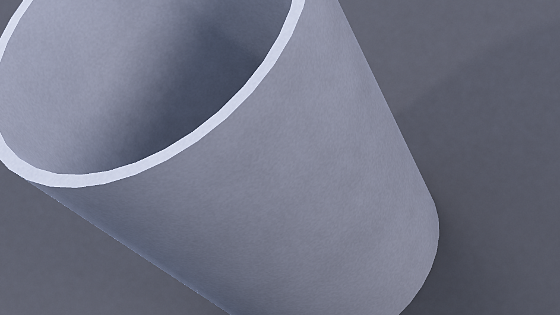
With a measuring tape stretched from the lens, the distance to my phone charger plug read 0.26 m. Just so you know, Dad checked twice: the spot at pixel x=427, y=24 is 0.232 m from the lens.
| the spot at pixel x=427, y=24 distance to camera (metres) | 0.232 |
